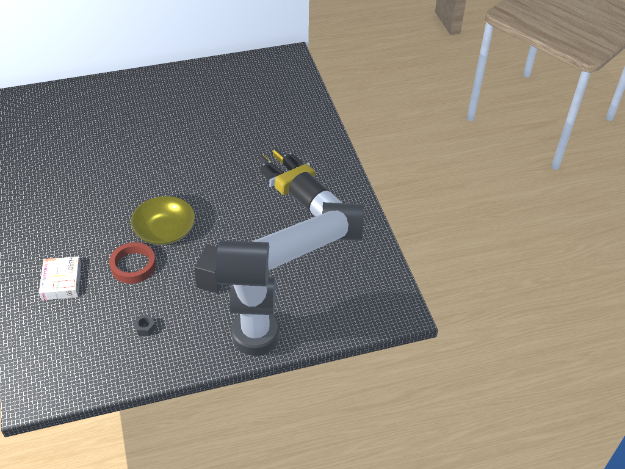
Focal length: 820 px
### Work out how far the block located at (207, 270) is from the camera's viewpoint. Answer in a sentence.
It's 5.7 feet away.

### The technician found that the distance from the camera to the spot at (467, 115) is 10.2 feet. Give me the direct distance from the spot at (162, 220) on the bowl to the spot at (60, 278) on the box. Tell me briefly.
0.9 feet

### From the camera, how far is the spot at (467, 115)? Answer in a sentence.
That's 10.2 feet.

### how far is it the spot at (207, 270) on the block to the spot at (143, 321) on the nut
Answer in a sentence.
It comes to 0.6 feet.

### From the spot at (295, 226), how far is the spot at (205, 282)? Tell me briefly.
1.1 feet

